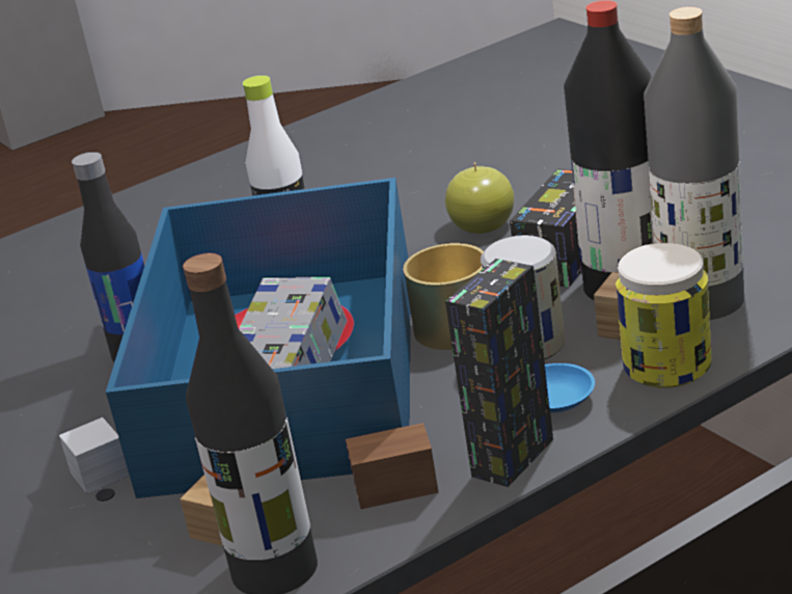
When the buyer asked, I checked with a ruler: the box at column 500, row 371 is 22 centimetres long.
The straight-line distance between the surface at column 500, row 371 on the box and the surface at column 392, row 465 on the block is 15 centimetres.
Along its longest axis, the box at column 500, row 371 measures 22 centimetres.
